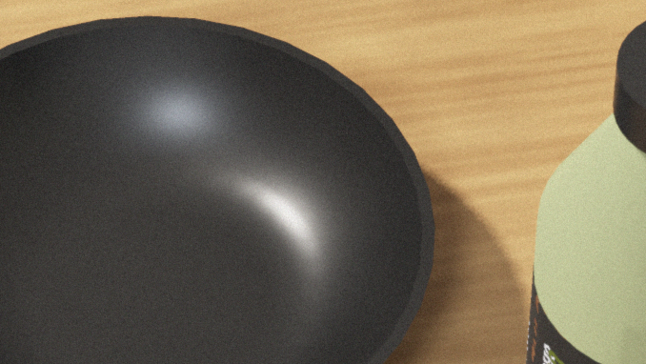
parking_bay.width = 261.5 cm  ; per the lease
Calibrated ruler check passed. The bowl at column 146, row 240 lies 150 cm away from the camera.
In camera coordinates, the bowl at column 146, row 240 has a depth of 150 cm.
